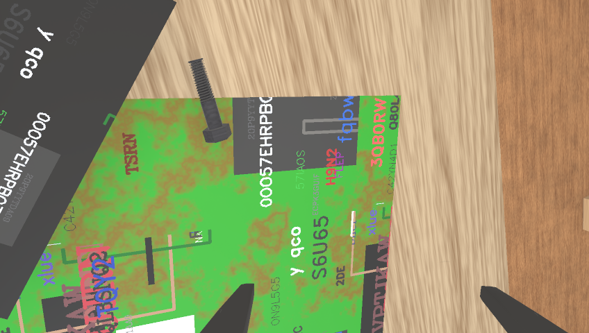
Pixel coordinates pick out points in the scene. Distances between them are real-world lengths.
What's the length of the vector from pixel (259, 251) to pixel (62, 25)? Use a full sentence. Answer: Going straight from pixel (259, 251) to pixel (62, 25) covers 154 mm.
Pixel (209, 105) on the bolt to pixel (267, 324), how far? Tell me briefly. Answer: Straight-line distance, pixel (209, 105) on the bolt to pixel (267, 324): 145 mm.
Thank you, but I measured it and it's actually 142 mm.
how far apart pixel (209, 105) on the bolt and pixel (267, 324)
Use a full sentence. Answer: A string stretched from pixel (209, 105) on the bolt to pixel (267, 324) would measure 142 mm.
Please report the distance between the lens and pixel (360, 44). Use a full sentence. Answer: The distance from the camera to pixel (360, 44) is 235 mm.
